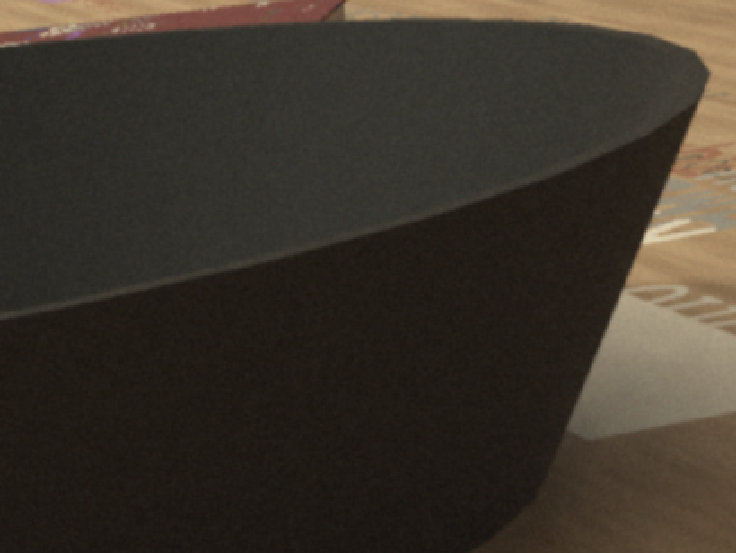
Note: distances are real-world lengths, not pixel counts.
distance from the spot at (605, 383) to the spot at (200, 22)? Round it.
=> 36 cm
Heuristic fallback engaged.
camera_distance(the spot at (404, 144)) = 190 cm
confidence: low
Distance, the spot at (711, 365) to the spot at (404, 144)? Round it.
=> 6 cm
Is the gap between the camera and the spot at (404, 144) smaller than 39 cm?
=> No
